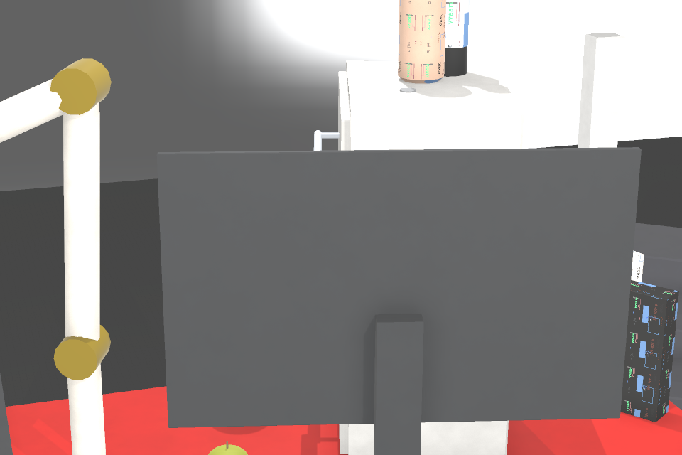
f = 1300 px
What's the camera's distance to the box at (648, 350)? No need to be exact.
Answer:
6 ft
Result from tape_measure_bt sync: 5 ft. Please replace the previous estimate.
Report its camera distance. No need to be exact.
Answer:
5 ft
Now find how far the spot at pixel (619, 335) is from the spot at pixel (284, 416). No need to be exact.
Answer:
1 ft
